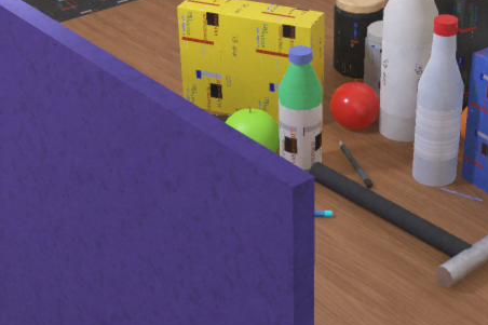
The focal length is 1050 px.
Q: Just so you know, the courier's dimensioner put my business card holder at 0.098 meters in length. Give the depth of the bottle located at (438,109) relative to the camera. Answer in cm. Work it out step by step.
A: True size ≈ 23.7 cm
Opposite edges: (433, 186), (446, 15)
Size in pixels = √((446 − 433)² + (186 − 15)²) = 171 px
Distance from the camera = focal length × true size ÷ size in pixels = 1050 × 23.7 ÷ 171 = 145.5 cm
